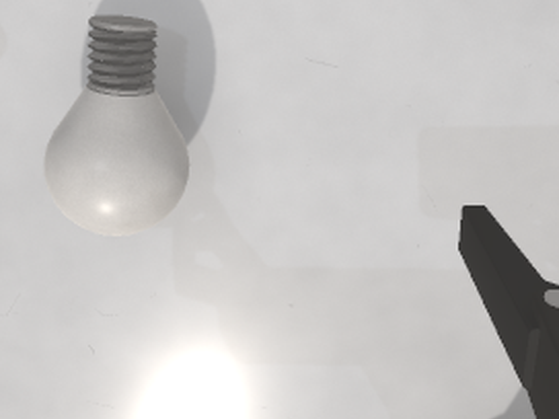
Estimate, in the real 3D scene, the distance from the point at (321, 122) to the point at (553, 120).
About 0.103 metres.
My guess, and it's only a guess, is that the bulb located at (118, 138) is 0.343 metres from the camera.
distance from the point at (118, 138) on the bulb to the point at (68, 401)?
About 0.183 metres.
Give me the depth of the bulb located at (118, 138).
About 0.222 metres.
